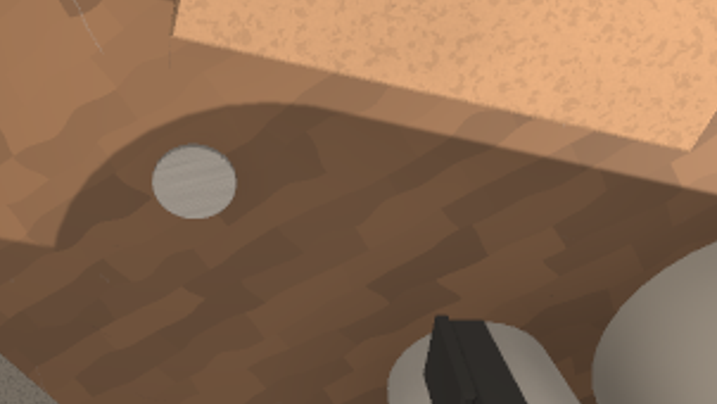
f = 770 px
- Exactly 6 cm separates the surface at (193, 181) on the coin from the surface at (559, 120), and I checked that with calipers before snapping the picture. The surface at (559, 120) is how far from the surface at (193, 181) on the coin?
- 6 cm.
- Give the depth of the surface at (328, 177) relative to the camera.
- 14 cm.
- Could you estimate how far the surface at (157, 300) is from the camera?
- 15 cm.
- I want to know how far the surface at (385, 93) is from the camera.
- 13 cm.
